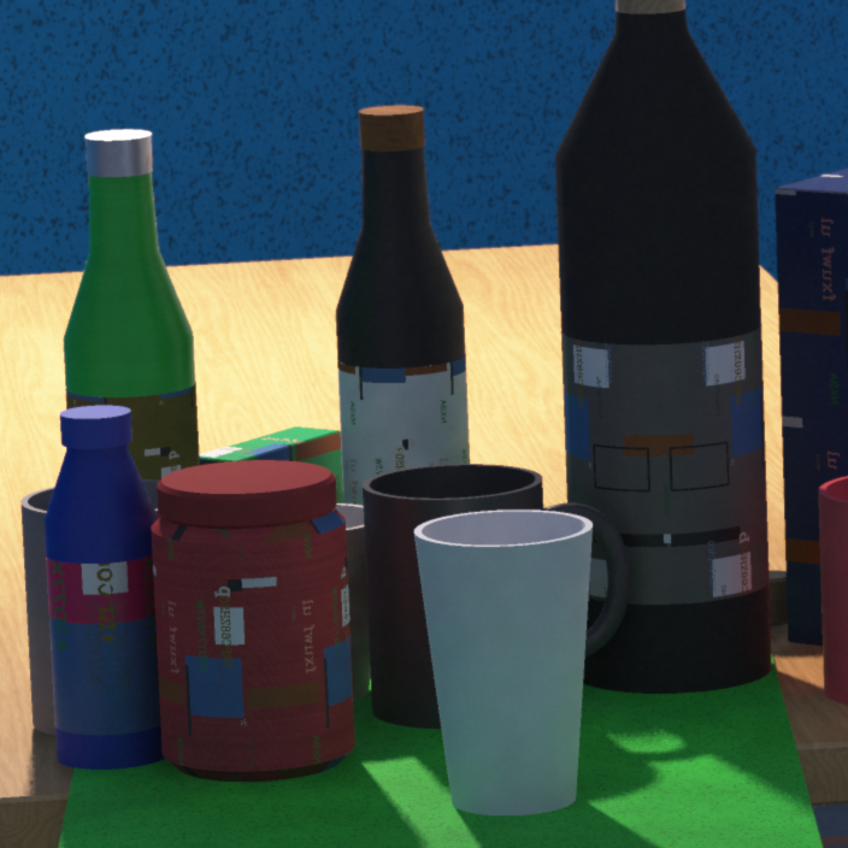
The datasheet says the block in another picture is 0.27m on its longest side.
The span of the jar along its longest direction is 0.14m.
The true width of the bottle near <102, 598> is 0.04m.
